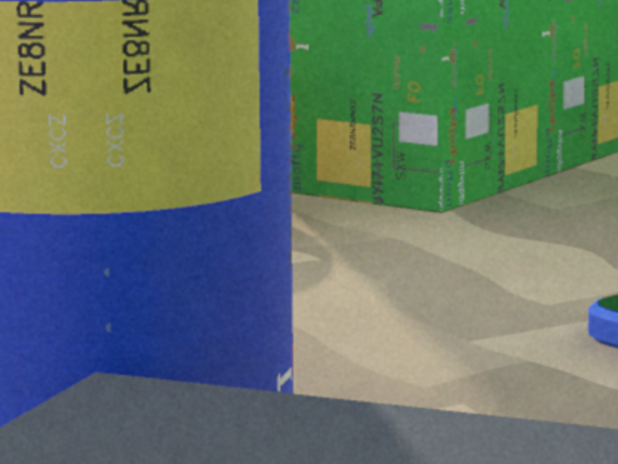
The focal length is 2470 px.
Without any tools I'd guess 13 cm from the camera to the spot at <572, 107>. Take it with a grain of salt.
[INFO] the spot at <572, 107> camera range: 74 cm
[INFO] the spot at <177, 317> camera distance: 43 cm
